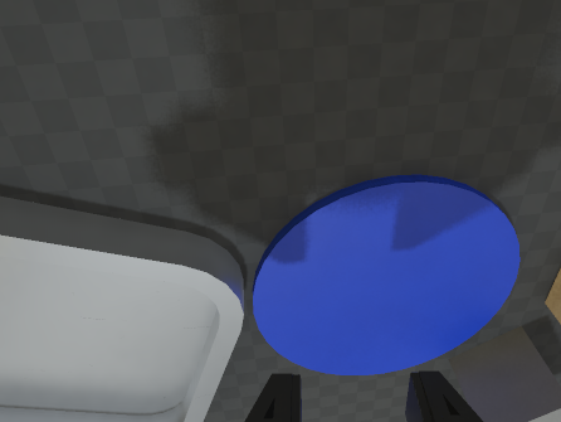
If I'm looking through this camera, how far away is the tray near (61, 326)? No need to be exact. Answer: 0.14 m
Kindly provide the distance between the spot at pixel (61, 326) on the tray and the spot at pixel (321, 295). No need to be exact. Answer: 0.08 m
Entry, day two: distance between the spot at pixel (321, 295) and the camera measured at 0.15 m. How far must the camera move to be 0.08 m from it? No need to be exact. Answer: 0.07 m
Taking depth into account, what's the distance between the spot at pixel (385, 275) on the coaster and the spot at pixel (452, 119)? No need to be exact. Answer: 0.06 m
